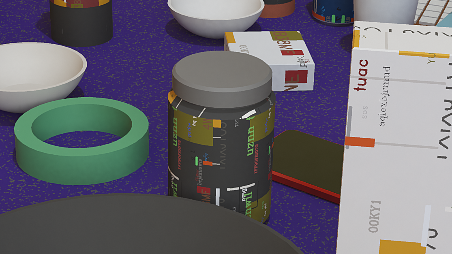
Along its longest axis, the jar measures 4.1 inches.
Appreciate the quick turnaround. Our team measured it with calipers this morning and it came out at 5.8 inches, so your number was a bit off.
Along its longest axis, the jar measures 5.8 inches.
